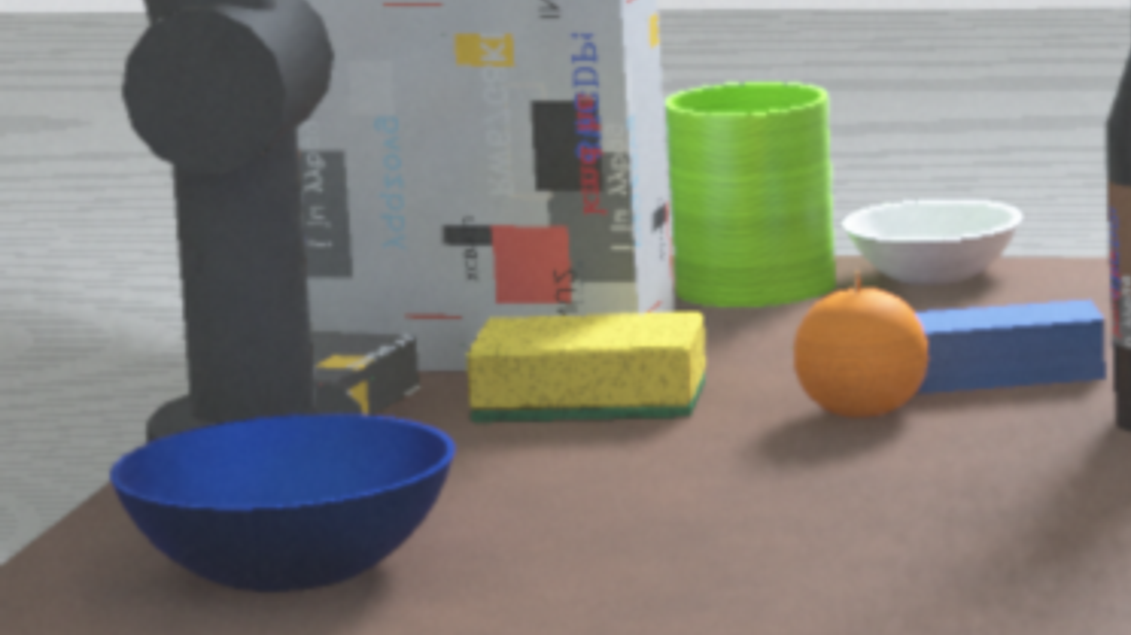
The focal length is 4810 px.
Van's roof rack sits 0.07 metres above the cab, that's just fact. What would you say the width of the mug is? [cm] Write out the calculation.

Distance ≈ 245.7 cm
Opposite edges: (669, 198), (830, 190)
Size in the image = sqrt((830 - 669)^2 + (198 - 190)^2) = 161 px
True size = distance * size in the image / focal length = 245.7 * 161 / 4810 = 8.2 cm
